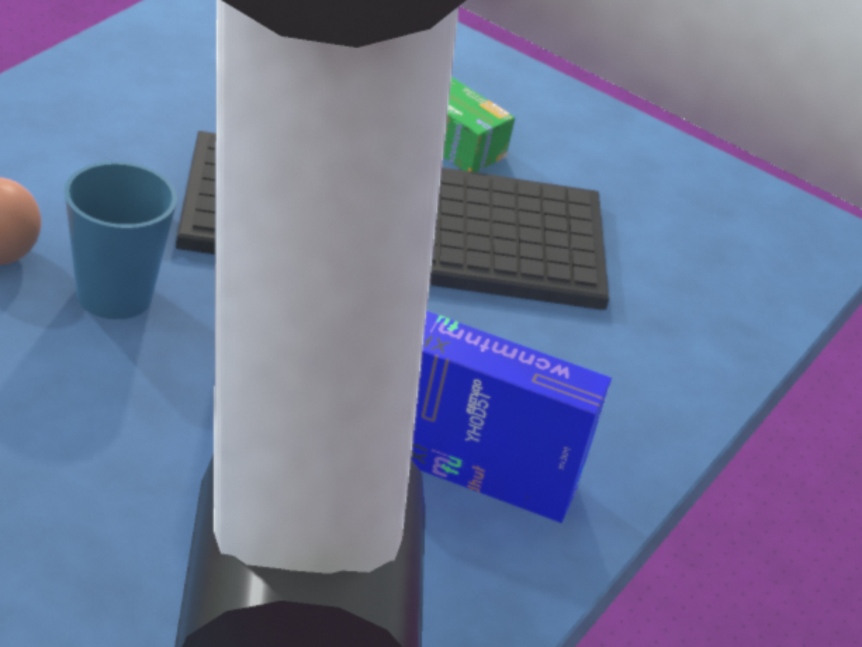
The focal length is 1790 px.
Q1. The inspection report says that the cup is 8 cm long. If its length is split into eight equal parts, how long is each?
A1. Going by the figure you gave, it's 1 cm.

